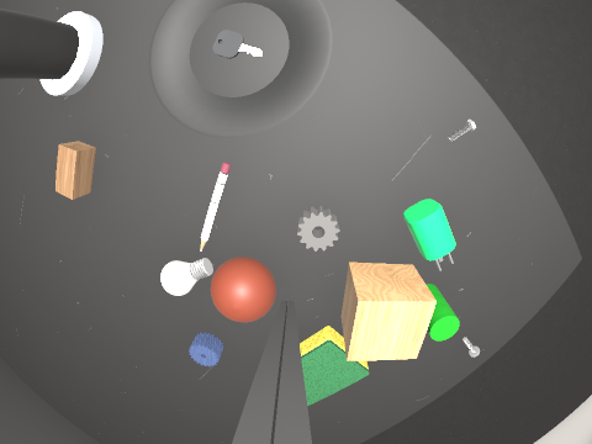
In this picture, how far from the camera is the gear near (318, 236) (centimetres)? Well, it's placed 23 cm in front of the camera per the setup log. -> That's 23 cm.
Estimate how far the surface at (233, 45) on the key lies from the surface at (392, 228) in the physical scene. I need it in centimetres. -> I get 20.3 cm.
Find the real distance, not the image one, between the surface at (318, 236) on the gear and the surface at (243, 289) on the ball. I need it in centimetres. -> Straight line: 7.3 cm.
